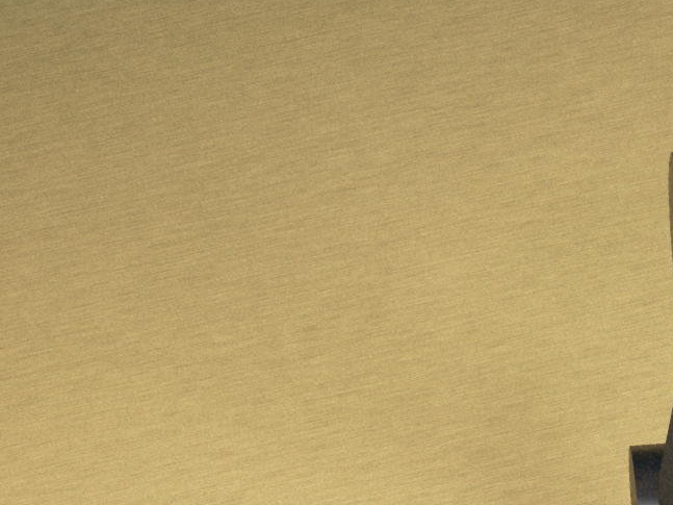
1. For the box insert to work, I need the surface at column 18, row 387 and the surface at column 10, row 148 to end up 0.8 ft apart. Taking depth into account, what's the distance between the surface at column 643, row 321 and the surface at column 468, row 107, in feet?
0.7 ft
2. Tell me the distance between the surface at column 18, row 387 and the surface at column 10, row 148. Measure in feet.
0.6 ft
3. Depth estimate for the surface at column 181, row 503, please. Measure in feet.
5.5 ft
